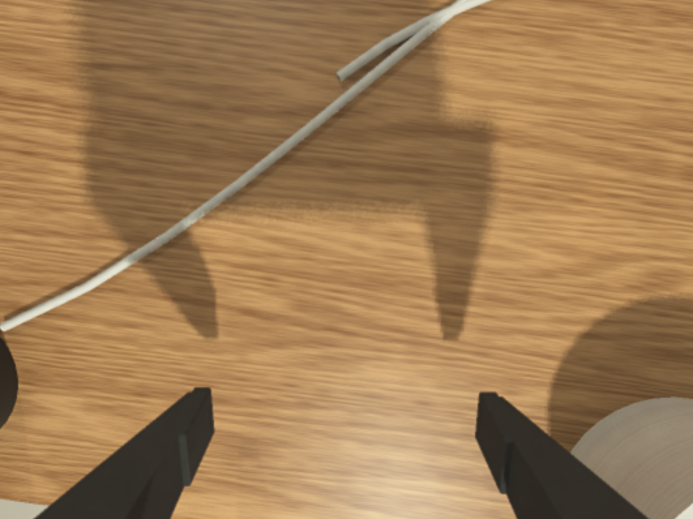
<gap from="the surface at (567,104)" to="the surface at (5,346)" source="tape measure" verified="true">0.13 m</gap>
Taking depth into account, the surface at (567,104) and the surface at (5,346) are 0.13 m apart.
